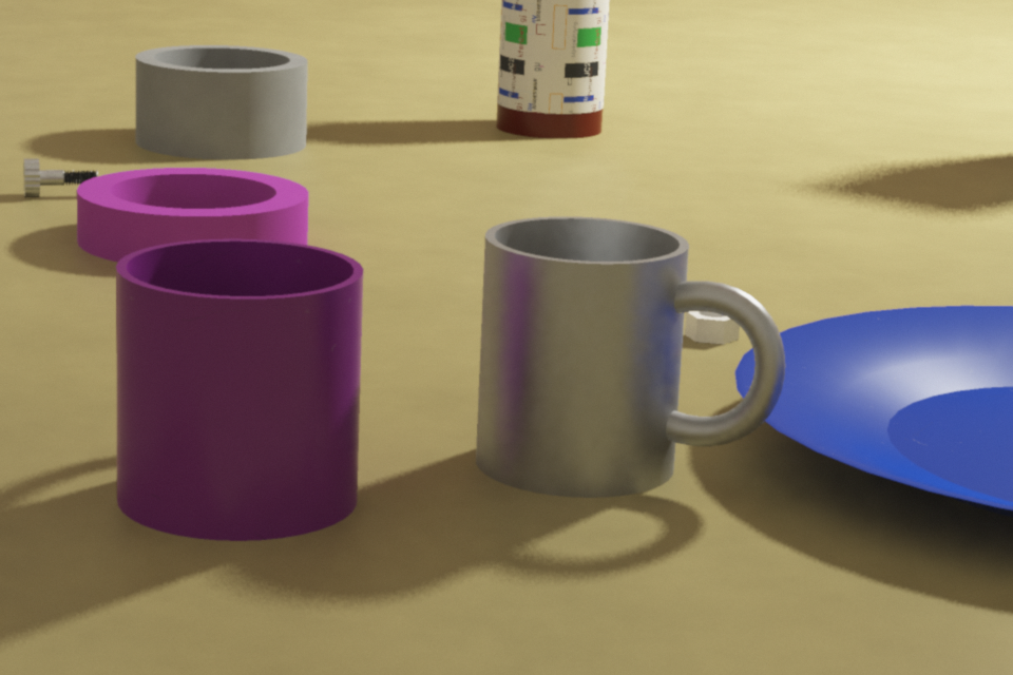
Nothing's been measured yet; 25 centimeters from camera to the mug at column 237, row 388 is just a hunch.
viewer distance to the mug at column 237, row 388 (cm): 67
